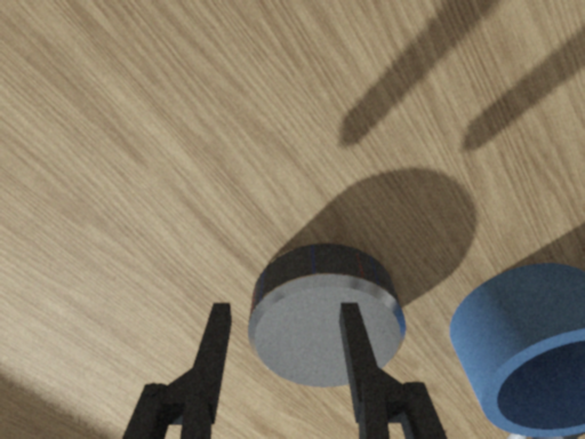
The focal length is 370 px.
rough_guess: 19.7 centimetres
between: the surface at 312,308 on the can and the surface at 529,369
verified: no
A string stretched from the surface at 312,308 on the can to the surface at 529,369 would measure 17.1 centimetres.
